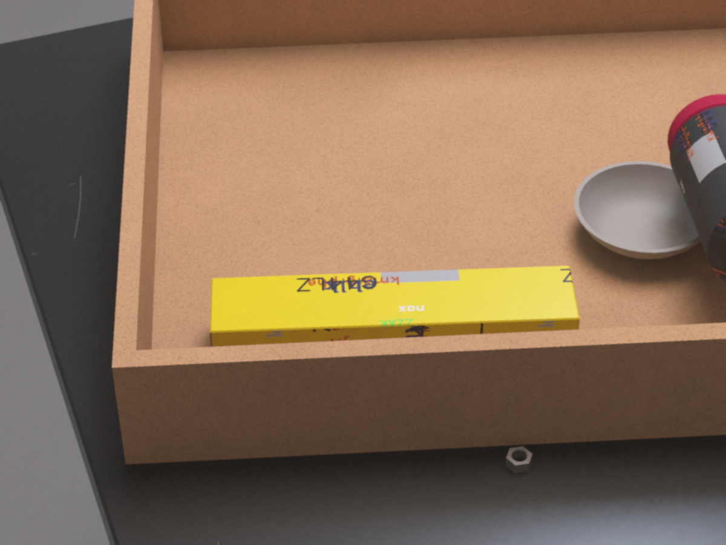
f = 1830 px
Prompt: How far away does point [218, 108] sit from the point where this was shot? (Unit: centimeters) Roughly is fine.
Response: 124 centimeters.

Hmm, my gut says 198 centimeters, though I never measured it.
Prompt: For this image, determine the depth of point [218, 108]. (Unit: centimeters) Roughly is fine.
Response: 124 centimeters.

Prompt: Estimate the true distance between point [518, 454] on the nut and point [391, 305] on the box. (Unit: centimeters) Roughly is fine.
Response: 11 centimeters.

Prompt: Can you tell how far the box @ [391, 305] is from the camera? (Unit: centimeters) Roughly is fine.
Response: 104 centimeters.

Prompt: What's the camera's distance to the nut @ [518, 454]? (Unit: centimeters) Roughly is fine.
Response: 100 centimeters.

